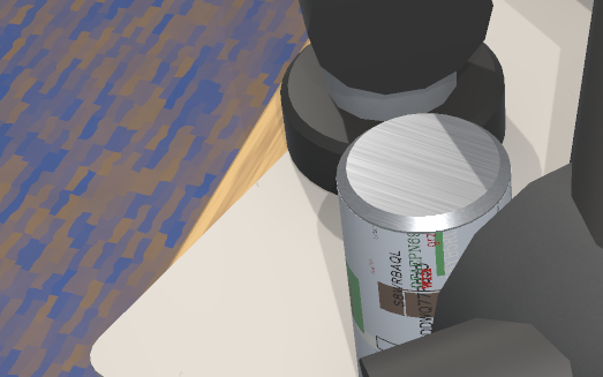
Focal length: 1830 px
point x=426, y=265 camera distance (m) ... 0.677
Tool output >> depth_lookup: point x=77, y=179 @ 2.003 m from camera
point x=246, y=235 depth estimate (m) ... 0.872
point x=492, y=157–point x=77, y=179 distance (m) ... 1.333
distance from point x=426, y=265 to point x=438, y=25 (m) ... 0.156
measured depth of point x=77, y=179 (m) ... 2.003
